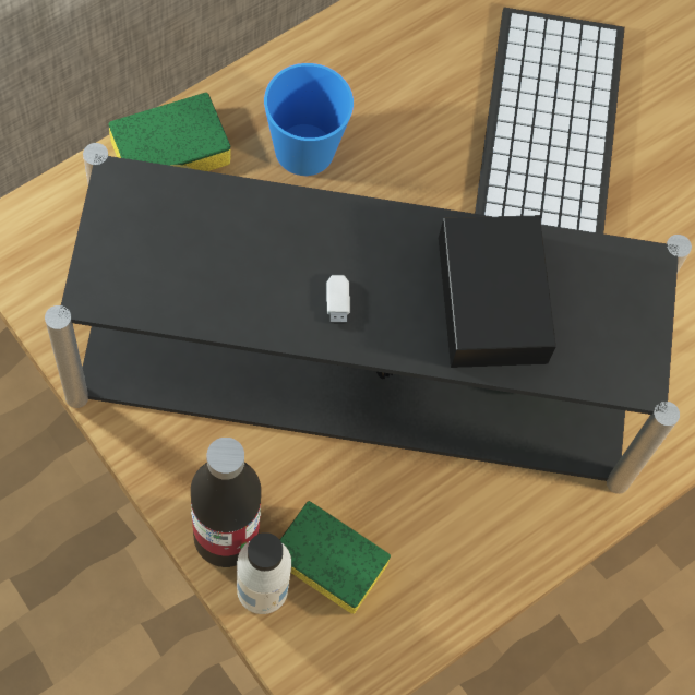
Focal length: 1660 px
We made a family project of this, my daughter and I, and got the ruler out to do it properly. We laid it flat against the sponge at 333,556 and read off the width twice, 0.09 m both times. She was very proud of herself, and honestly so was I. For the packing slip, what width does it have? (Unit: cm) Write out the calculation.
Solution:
Actual size ~ 9.0 cm (as stated)
There's nothing to calculate: the width is 9.0 cm.
